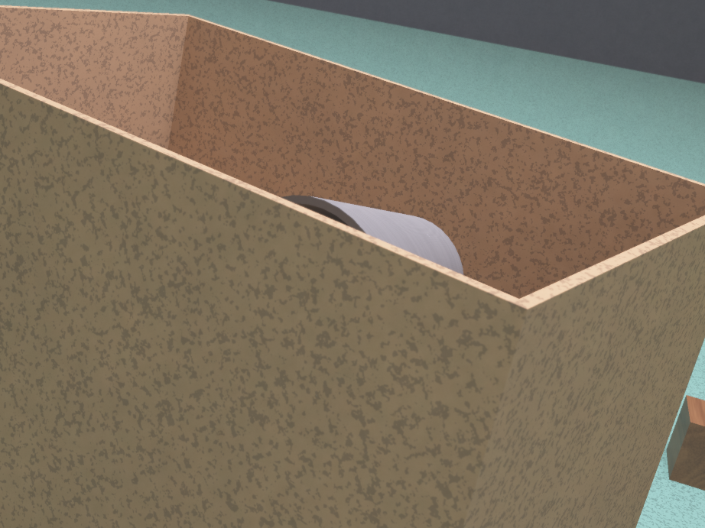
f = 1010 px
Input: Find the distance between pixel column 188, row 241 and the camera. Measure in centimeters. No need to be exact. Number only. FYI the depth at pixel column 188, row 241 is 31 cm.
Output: 31
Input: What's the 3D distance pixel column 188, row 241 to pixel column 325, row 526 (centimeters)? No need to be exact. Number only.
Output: 10
